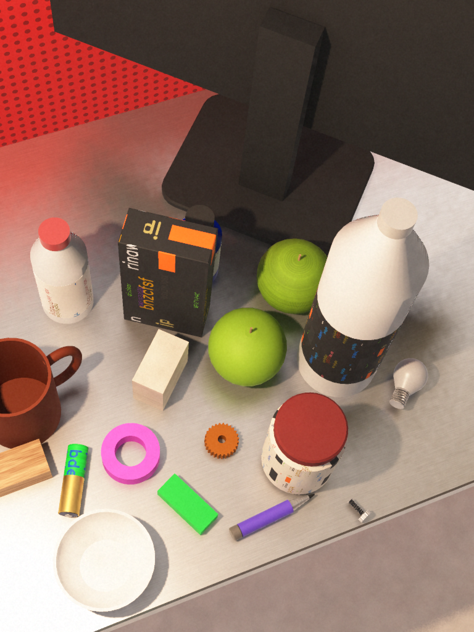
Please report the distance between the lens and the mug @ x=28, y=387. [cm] 103.3 cm
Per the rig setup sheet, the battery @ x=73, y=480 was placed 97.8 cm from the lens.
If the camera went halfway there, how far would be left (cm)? 48.9 cm
